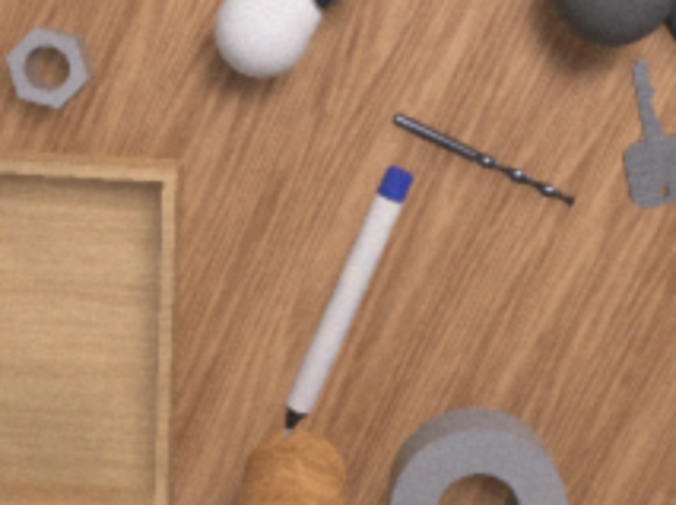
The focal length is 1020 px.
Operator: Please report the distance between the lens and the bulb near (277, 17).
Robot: In camera coordinates, the bulb near (277, 17) has a depth of 33.9 centimeters.
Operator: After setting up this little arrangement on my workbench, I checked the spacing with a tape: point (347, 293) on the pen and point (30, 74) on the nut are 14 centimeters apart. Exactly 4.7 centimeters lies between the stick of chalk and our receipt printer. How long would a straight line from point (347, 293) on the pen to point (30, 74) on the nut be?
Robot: From point (347, 293) on the pen to point (30, 74) on the nut it is 14 centimeters.
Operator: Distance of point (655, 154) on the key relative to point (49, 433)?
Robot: In the real scene, point (655, 154) on the key and point (49, 433) are separated by 25.5 centimeters, point to point.
